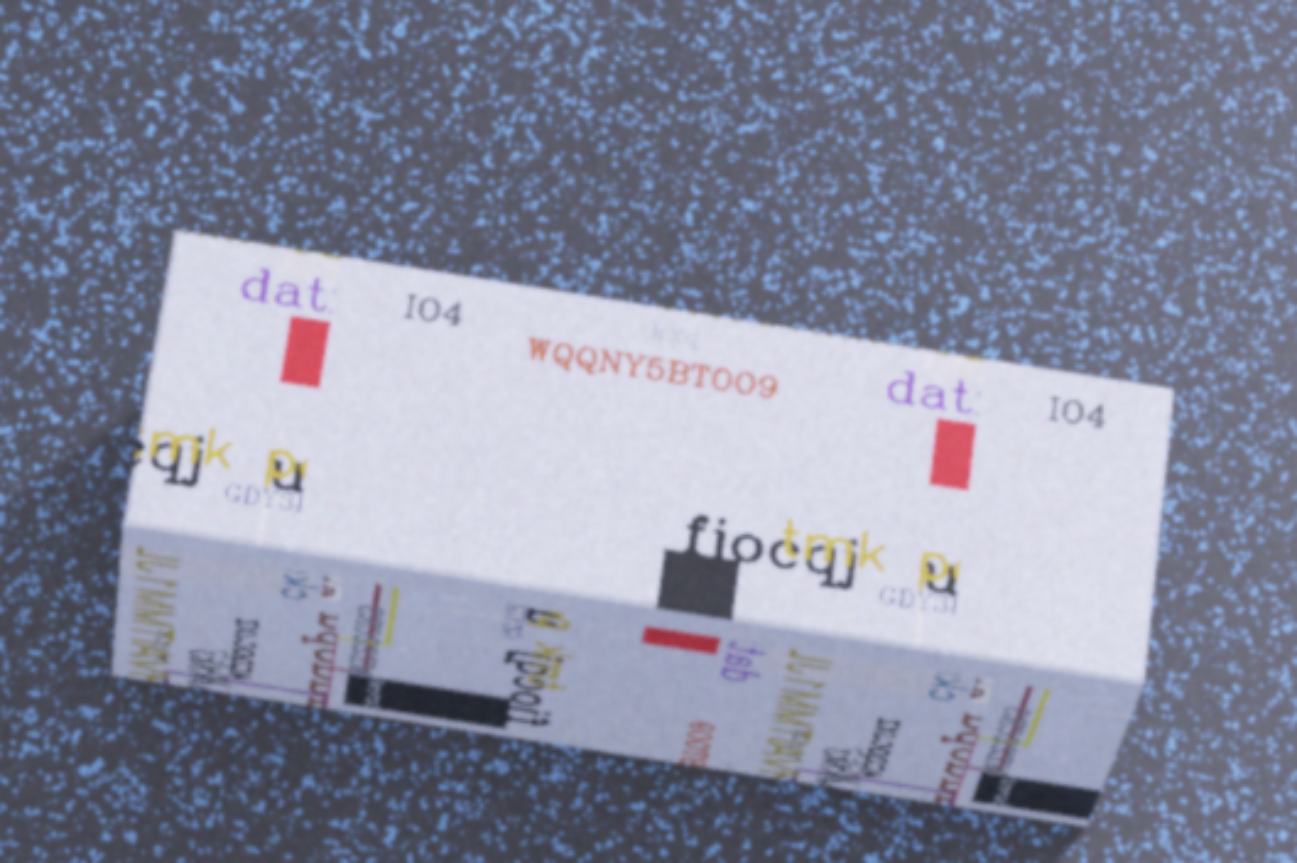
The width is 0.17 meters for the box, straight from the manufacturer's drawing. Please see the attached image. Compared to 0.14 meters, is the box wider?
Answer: yes
